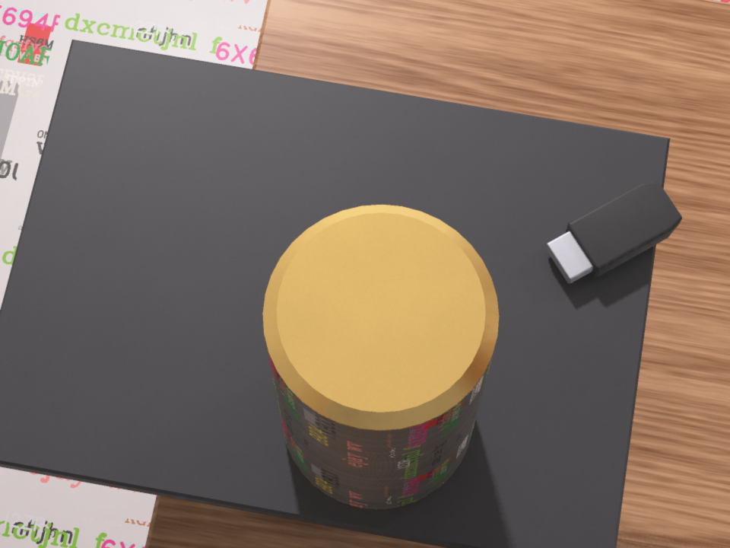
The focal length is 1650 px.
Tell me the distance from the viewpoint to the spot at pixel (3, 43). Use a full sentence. The z-distance from the camera to the spot at pixel (3, 43) is 1.524m.
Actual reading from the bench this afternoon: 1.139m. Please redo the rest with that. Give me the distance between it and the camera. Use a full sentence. The camera sees the spot at pixel (3, 43) at a depth of 1.139m.
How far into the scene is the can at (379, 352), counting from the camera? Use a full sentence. The depth of the can at (379, 352) is 0.338m.
